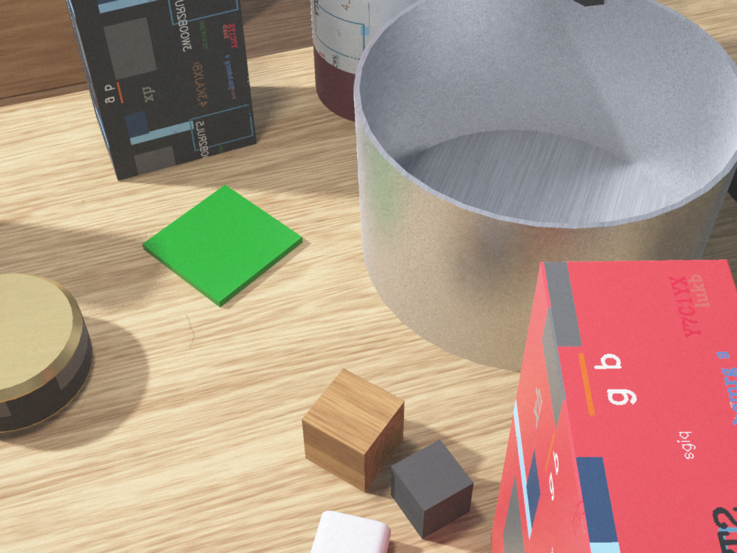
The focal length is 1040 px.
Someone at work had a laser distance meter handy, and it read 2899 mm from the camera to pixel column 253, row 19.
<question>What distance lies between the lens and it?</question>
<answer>2899 mm</answer>
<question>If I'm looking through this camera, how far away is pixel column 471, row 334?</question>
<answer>~740 mm</answer>
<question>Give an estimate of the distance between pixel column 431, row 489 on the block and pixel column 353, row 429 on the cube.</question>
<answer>~62 mm</answer>
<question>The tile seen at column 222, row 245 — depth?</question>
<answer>~833 mm</answer>
